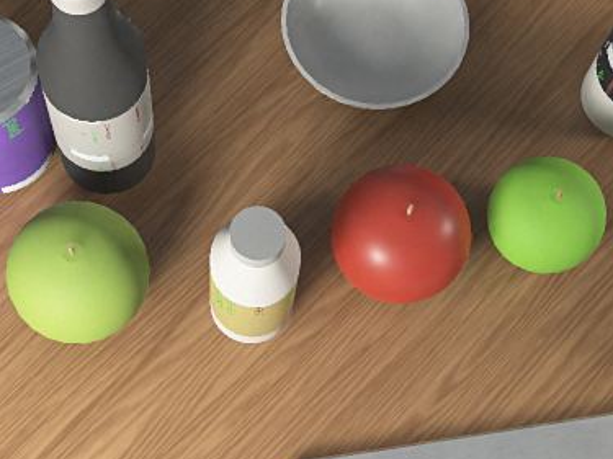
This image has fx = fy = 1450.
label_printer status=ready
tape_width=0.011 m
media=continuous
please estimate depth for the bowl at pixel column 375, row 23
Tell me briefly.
The z-distance from the camera to the bowl at pixel column 375, row 23 is 0.947 m.
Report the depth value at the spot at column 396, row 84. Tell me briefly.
The spot at column 396, row 84 sits 0.932 m from the camera.
